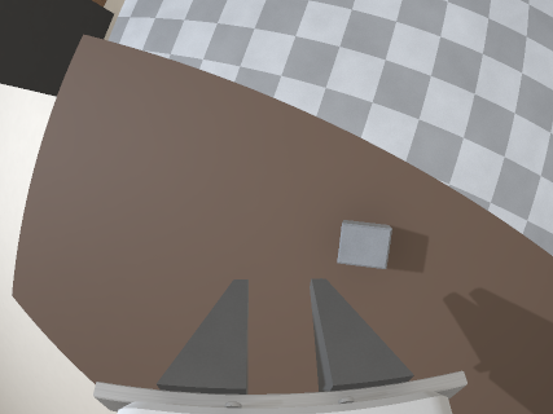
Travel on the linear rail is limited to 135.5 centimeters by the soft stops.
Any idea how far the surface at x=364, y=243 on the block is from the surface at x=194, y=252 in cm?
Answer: 13 centimeters
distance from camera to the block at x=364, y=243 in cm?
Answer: 18.9 centimeters
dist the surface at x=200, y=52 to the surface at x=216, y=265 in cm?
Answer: 17.1 centimeters
